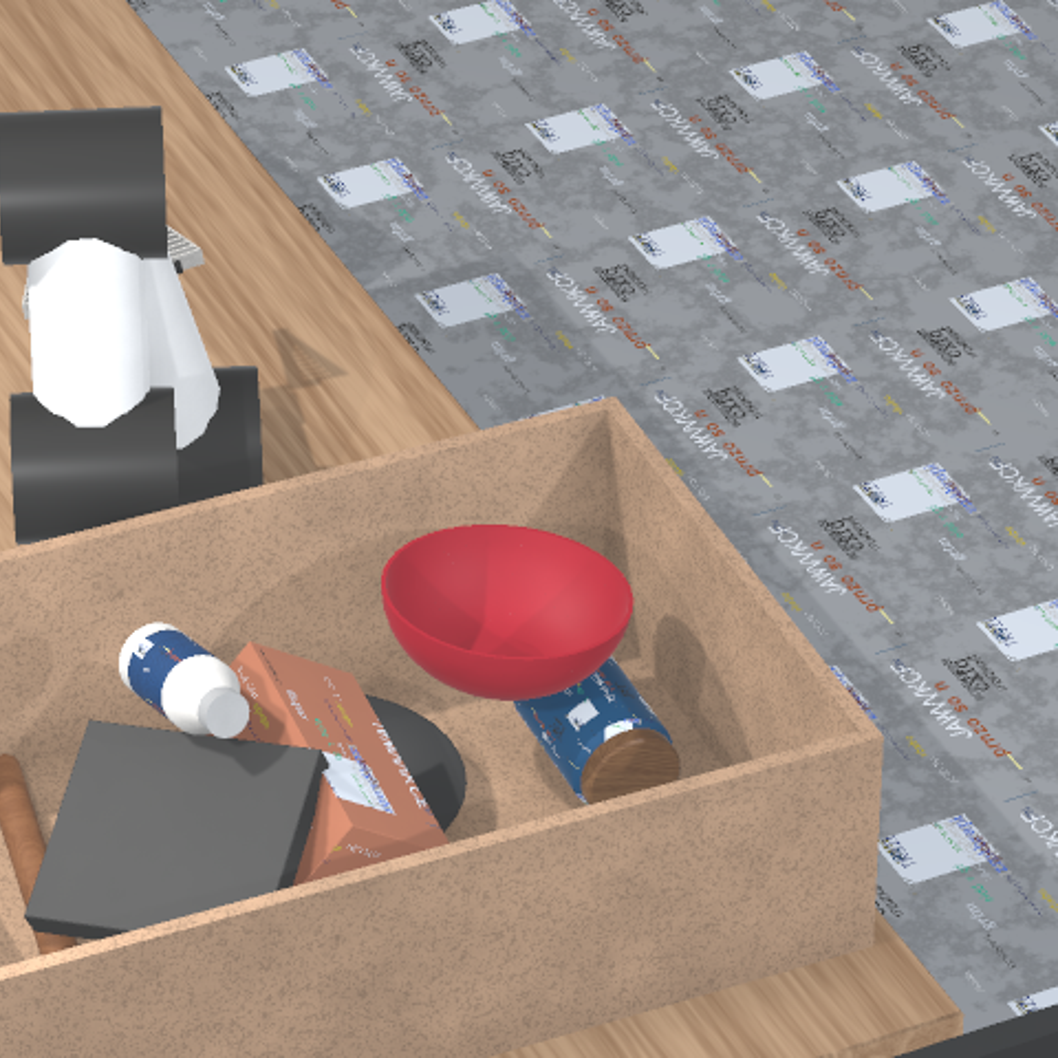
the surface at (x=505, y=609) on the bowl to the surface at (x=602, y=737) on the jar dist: 0.4 ft.
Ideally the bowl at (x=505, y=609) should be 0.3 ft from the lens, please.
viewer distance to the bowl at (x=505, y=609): 12.7 ft.
